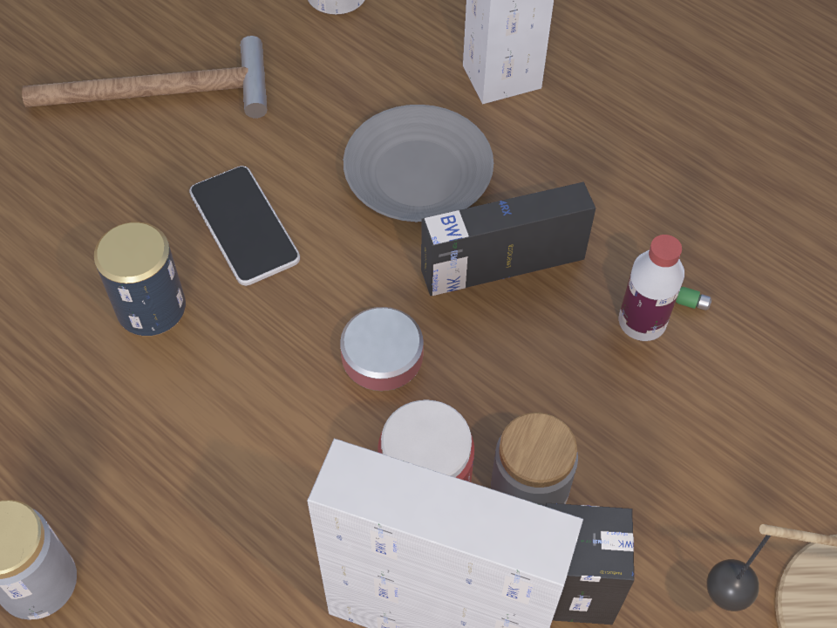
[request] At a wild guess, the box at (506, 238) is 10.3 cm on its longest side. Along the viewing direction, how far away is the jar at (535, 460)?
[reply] around 104.6 cm
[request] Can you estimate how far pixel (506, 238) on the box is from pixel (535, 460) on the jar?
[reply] around 26.1 cm
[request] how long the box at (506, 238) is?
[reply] around 18.5 cm
